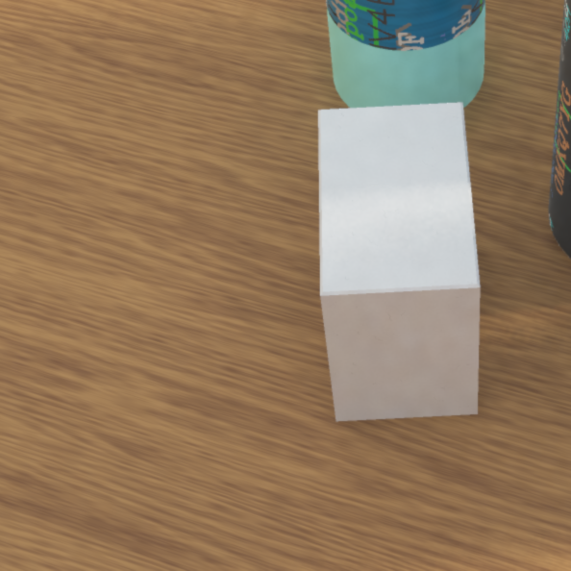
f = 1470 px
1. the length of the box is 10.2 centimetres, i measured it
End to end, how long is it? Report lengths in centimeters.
10.2
